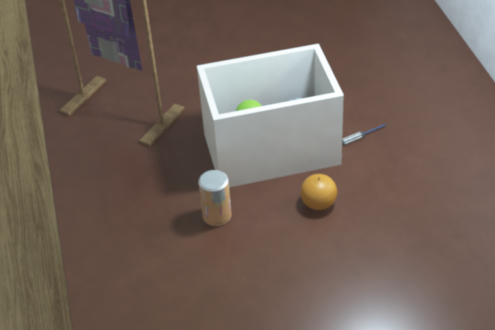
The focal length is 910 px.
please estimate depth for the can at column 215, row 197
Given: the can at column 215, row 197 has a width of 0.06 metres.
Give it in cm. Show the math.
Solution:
Real size = 6.0 cm, as given
Edges: (200, 199), (229, 196)
Size in pixels = √((229 − 200)² + (199 − 196)²) = 29 px
Distance = focal length × real size / size in pixels = 910 × 6.0 / 29 = 188.3 cm
